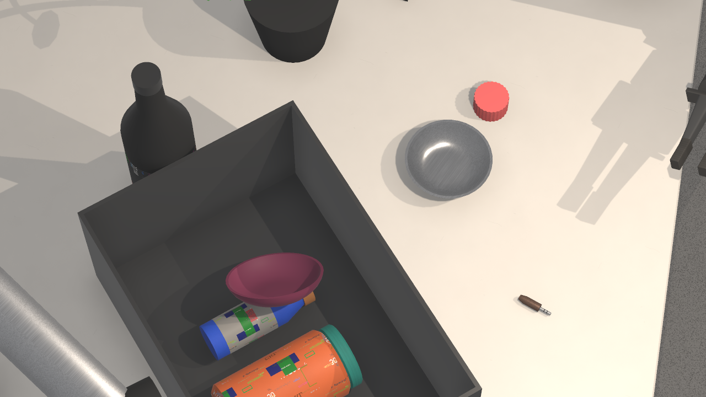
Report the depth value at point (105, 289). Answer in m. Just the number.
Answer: 2.22
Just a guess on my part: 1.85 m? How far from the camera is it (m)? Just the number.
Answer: 2.22
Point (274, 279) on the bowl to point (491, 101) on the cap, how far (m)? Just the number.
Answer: 0.33
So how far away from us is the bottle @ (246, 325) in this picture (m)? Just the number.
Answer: 2.17
